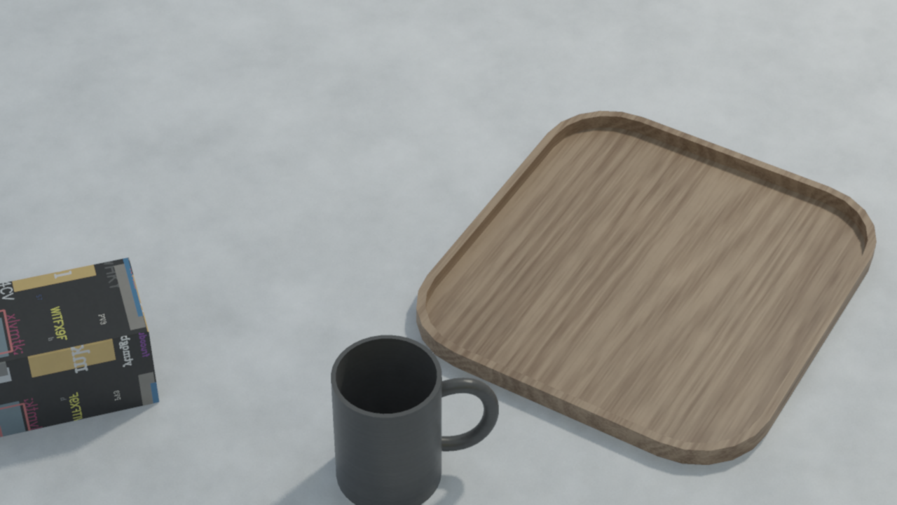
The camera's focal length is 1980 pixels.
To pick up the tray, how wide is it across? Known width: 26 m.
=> That 26 m doesn't fit this picture. I'd estimate 26 centimetres.
